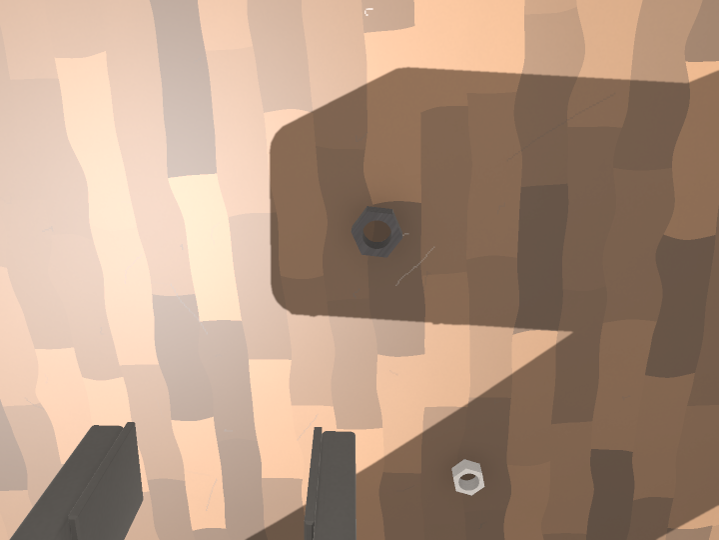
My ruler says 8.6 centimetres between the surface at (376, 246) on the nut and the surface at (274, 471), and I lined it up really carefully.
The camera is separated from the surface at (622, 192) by 15.4 centimetres.
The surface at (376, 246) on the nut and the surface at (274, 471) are 8.6 centimetres apart.
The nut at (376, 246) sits 15.8 centimetres from the camera.
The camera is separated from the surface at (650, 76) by 14.5 centimetres.
